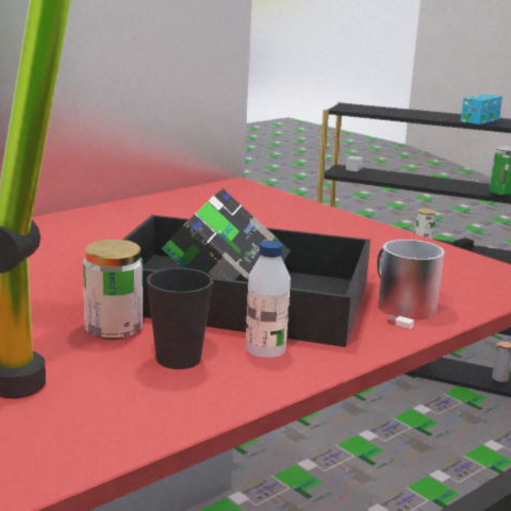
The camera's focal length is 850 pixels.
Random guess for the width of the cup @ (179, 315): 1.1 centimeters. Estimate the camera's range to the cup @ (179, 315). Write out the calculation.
Actual size ≈ 7.1 cm
Edge pixels: (151, 318), (207, 318)
Size in pixels = 207 - 151 = 56 px
Depth = focal length · actual size / size in pixels = 850 · 7.1 / 56 = 107.8 cm
